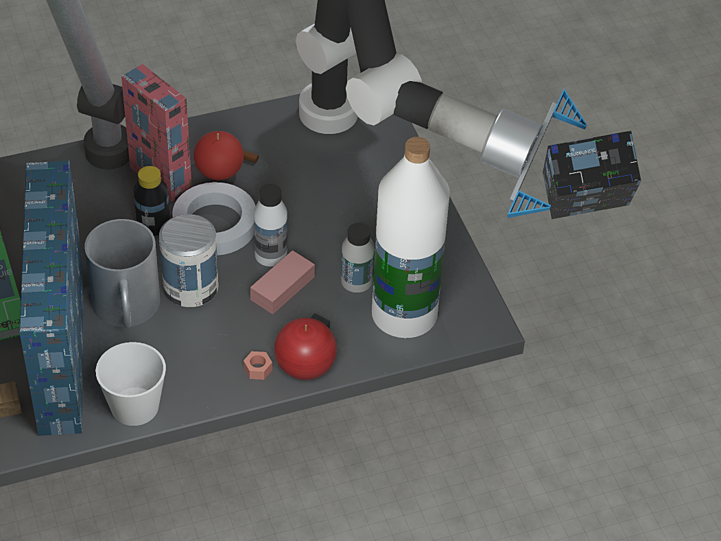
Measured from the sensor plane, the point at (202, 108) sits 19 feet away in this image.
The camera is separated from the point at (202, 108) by 19 feet.
